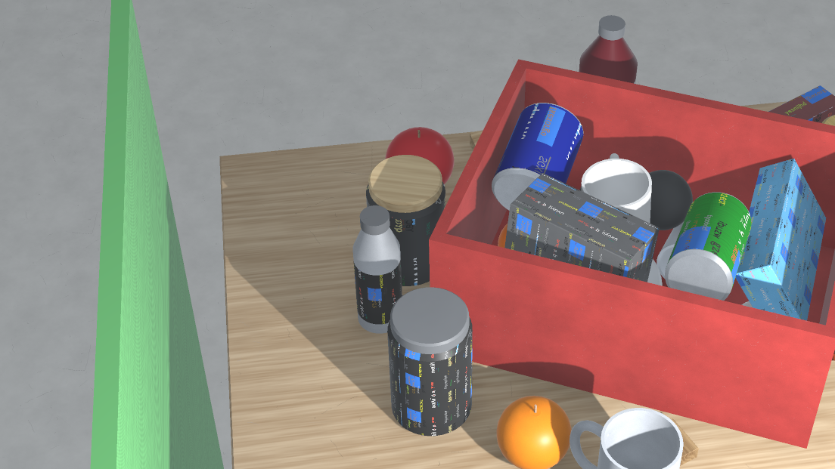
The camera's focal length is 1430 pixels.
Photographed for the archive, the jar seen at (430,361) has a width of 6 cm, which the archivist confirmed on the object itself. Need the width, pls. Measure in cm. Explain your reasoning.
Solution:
True size = 6.0 cm (given)
So the width is 6.0 cm.
